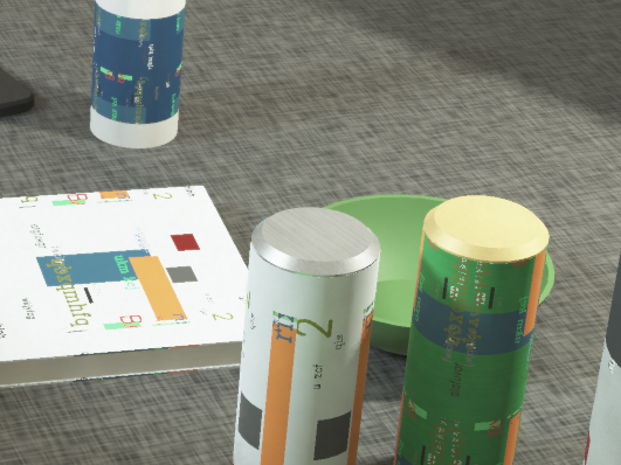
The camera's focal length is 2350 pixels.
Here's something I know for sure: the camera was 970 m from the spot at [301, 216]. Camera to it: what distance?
That 970 m doesn't fit this picture. I'd estimate 972 millimetres.
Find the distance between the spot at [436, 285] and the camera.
977 millimetres
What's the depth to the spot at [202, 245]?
1184 millimetres
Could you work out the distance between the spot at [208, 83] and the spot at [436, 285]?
435 millimetres
